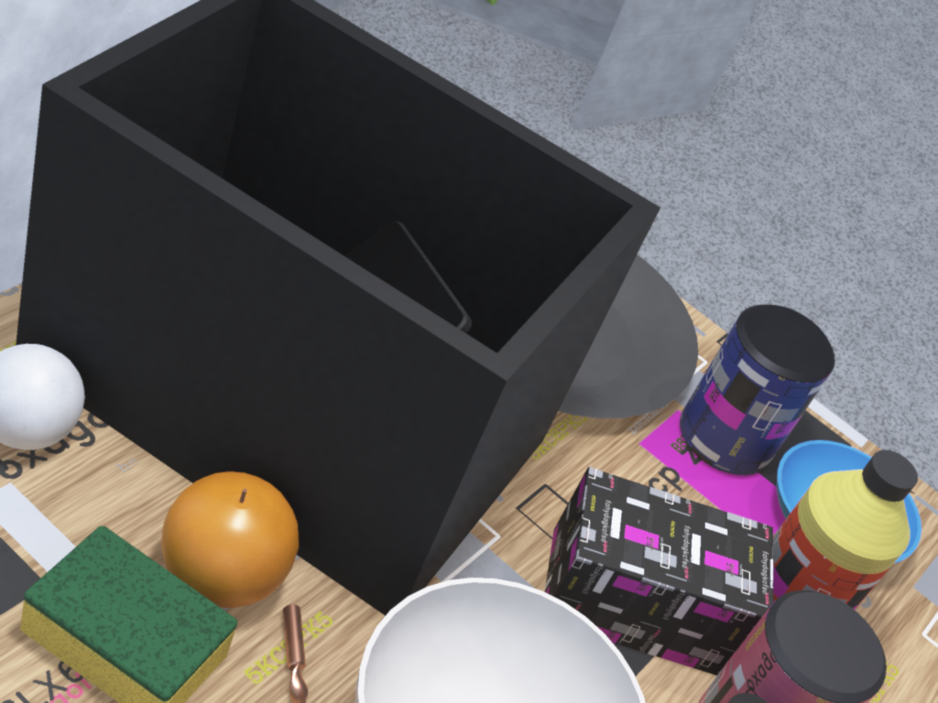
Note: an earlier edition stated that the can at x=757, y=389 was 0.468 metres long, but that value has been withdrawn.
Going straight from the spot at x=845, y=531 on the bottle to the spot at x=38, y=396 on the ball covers 0.489 metres.
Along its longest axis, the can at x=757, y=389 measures 0.126 metres.
